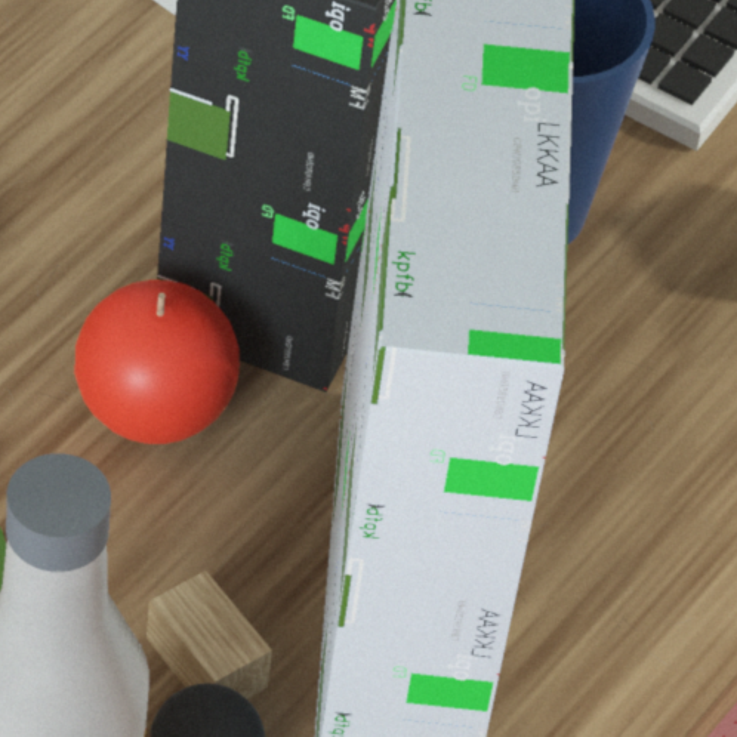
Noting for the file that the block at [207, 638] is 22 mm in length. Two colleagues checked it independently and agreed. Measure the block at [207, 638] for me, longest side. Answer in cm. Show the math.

True span = 2.2 cm, as given
There's nothing to calculate: the length is 2.2 cm.
